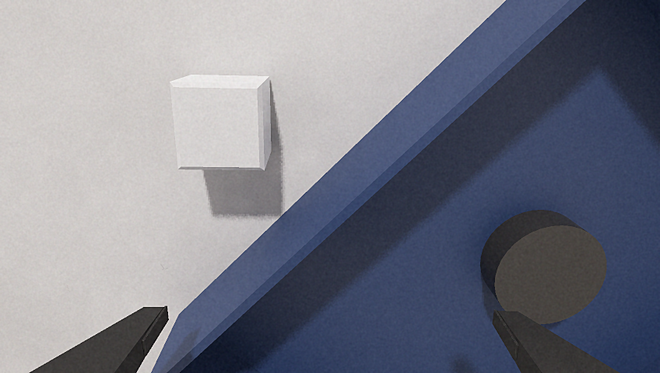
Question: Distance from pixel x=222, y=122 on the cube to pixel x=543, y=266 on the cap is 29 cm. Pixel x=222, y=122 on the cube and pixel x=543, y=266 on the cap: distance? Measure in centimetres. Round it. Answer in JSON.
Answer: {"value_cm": 29}

